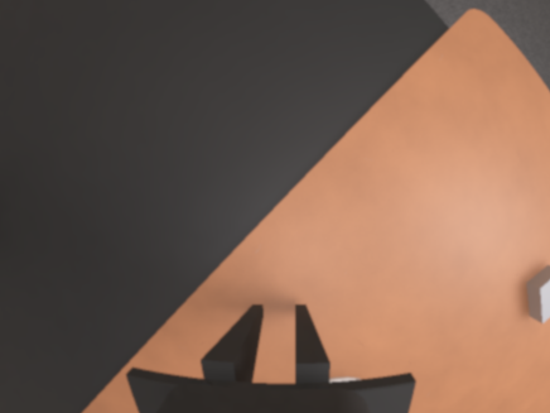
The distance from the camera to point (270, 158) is 15.5 centimetres.
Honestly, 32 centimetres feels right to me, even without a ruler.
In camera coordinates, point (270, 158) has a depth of 15.5 centimetres.
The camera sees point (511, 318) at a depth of 14.5 centimetres.
